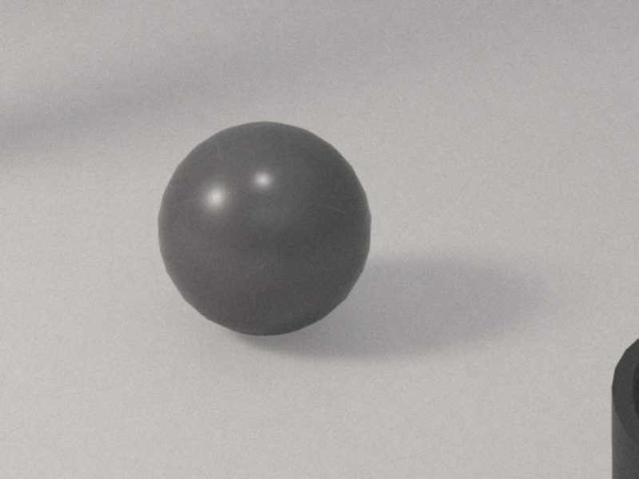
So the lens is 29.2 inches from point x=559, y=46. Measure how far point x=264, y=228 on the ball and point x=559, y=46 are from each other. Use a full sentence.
Point x=264, y=228 on the ball and point x=559, y=46 are 14.7 inches apart.

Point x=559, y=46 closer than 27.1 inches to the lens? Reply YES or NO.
NO.

